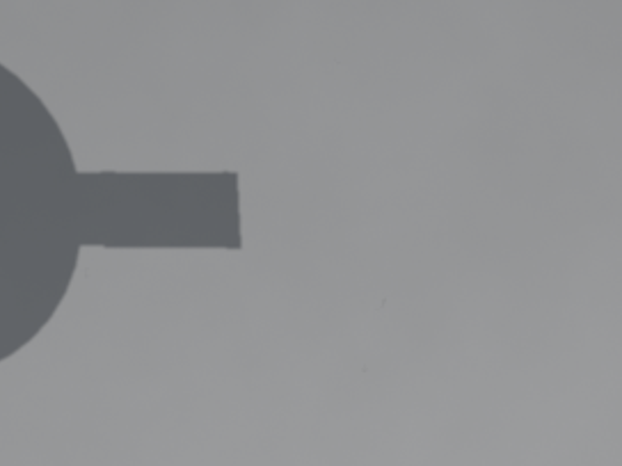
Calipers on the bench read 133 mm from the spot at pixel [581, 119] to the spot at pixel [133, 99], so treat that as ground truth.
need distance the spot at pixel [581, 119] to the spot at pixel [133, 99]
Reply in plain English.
The segment joining the spot at pixel [581, 119] and the spot at pixel [133, 99] has a length of 133 mm.
